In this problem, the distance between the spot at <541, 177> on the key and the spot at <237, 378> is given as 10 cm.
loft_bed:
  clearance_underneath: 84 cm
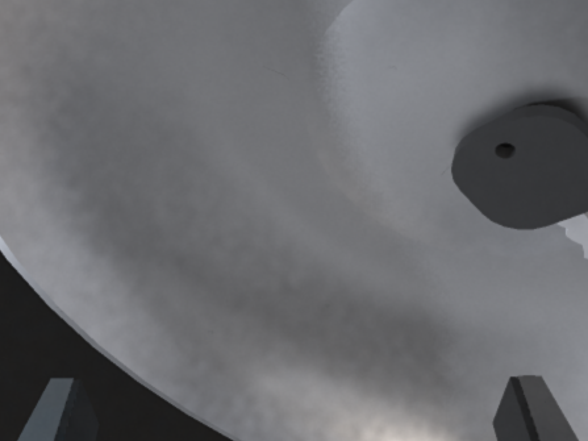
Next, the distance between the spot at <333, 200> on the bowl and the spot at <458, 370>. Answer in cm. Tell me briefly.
It comes to 6.2 cm.
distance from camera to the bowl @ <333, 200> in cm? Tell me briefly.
It's 16.1 cm away.
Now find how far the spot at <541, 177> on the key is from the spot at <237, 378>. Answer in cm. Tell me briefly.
It comes to 10 cm.
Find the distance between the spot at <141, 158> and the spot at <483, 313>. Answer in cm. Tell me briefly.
It comes to 10.1 cm.
